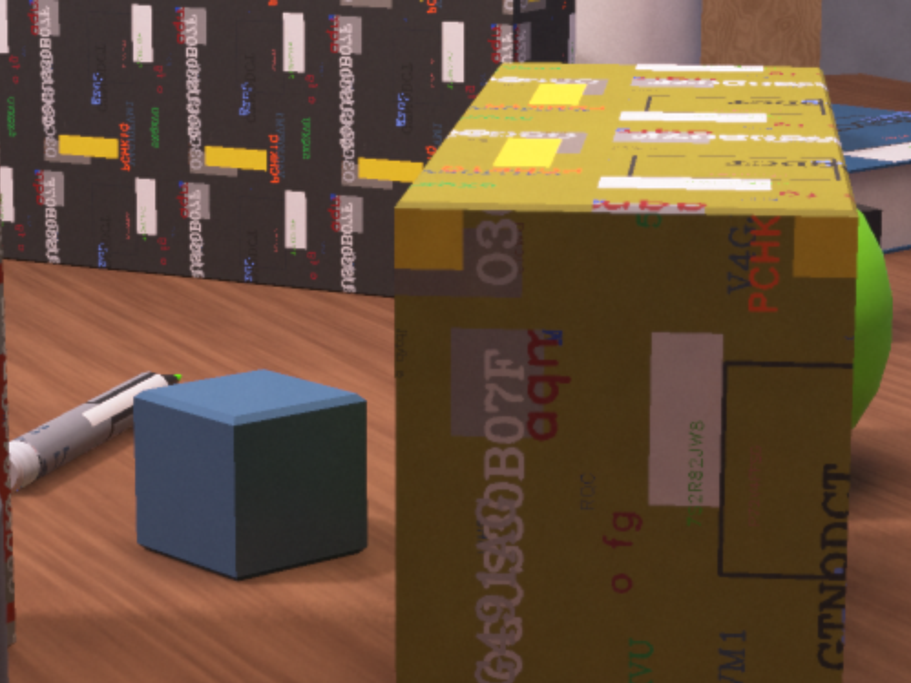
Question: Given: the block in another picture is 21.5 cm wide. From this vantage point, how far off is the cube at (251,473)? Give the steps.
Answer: Real span ≈ 4.4 cm
Edge pixels: (136, 474), (366, 474)
Span in pixels = 366 - 136 = 230 px
Focal length ≈ 2900 px
Depth = focal length * real span / span in pixels = 2900 * 4.4 / 230 = 55.5 cm
